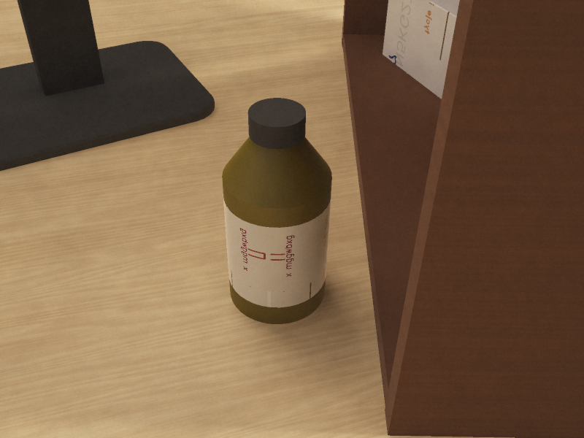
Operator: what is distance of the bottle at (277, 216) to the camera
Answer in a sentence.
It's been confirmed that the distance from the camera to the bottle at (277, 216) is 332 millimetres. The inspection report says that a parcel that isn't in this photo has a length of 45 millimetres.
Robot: It's 332 millimetres away.
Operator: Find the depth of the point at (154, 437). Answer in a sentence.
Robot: It's 326 millimetres away.
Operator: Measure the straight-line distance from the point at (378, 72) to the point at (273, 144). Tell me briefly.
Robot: Straight line: 324 millimetres.
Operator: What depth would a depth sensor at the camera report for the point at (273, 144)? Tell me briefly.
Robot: 322 millimetres from the camera.
